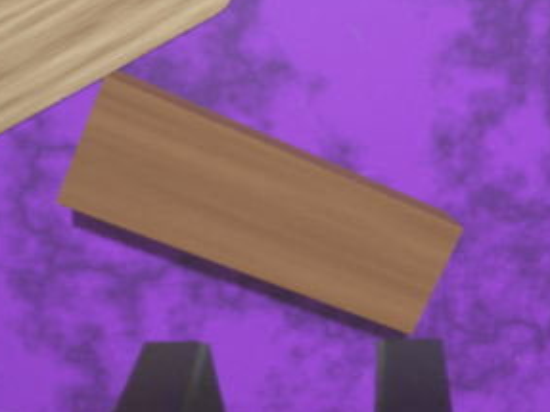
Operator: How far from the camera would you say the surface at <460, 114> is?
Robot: 211 millimeters.
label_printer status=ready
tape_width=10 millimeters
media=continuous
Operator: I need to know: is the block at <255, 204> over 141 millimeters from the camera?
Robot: Yes.
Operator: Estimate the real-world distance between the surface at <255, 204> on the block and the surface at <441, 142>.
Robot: 59 millimeters.
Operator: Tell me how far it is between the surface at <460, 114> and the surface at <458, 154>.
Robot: 12 millimeters.
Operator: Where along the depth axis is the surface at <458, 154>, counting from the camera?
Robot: 214 millimeters.
